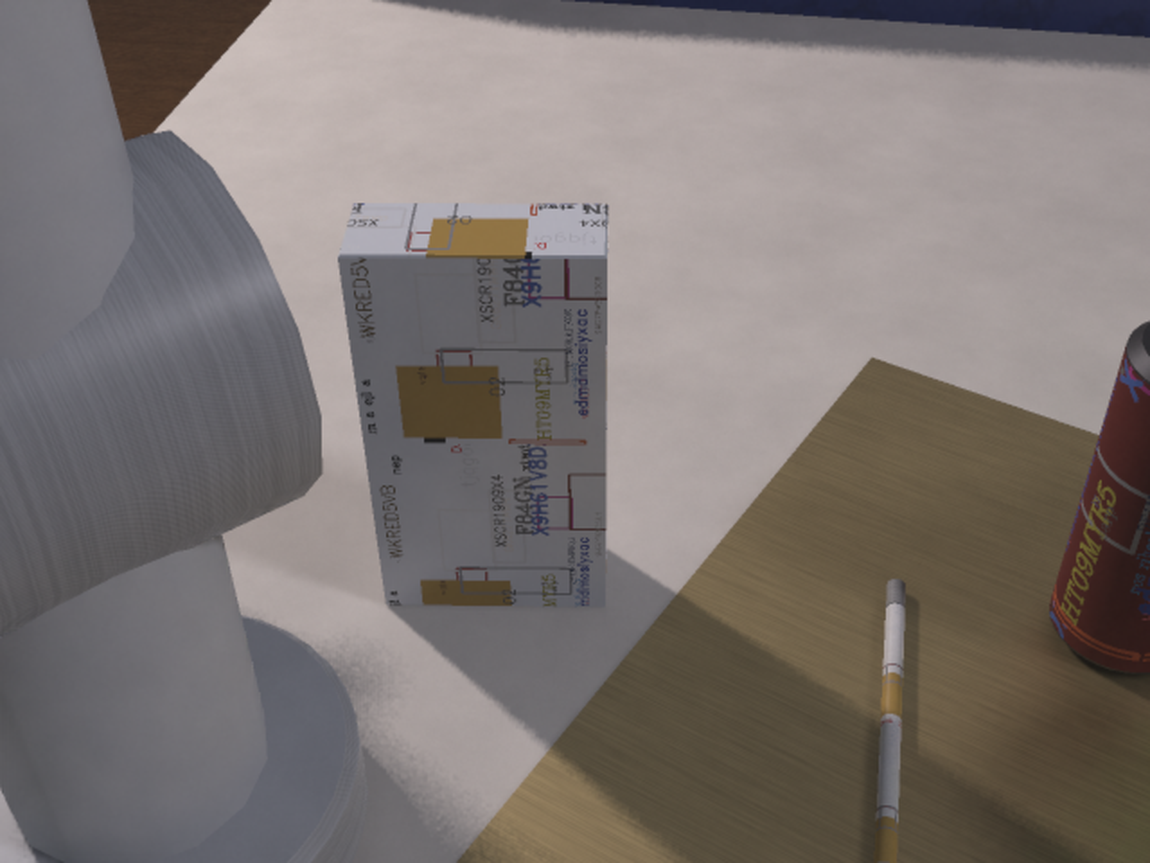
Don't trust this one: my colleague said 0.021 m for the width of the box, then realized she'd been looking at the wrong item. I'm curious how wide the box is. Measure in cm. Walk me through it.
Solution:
Distance ≈ 49.0 cm
Endpoints: (358, 405), (606, 405)
Apparent size = 606 − 358 = 248 px
Focal length ≈ 1390 px
Real size = distance × apparent size ÷ focal length = 49.0 × 248 ÷ 1390 = 8.7 cm
